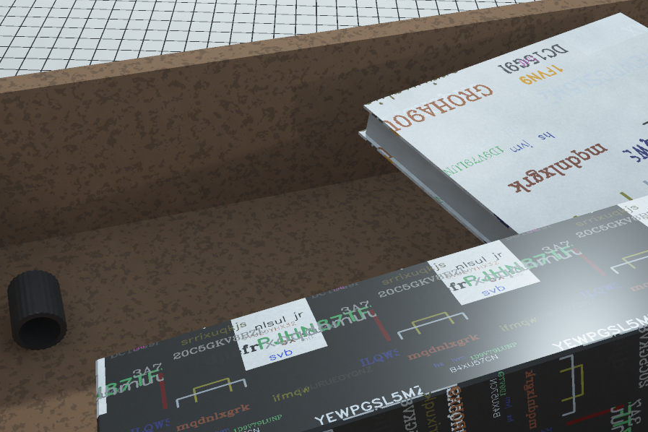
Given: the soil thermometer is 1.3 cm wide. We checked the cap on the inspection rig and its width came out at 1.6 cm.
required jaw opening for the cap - 1.6 cm
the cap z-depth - 24.5 cm
